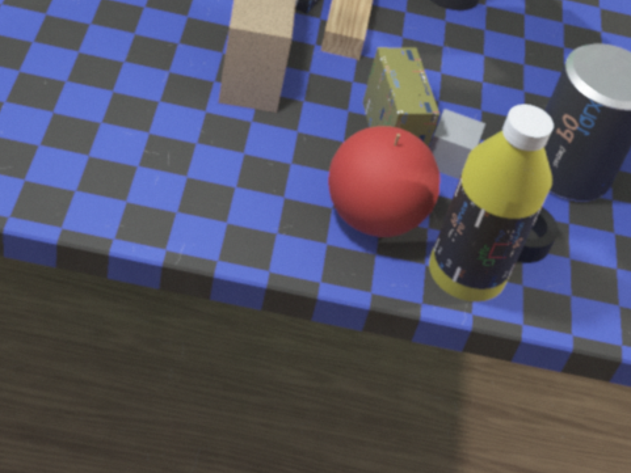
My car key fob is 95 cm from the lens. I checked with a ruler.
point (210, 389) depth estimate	161.3 cm
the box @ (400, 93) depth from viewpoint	91.1 cm
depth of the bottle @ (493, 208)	79.5 cm
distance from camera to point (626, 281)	90.8 cm
